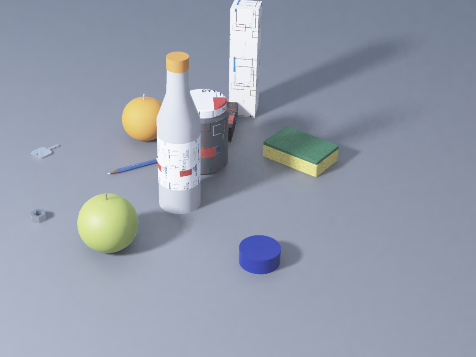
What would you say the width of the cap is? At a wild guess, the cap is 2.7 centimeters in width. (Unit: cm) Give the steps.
Depth ≈ 112.1 cm
Opposite edges: (239, 254), (280, 254)
Size in pixels = 280 - 239 = 41 px
Focal length ≈ 870 px
True size = depth × size in pixels / focal length = 112.1 × 41 / 870 = 5.3 cm
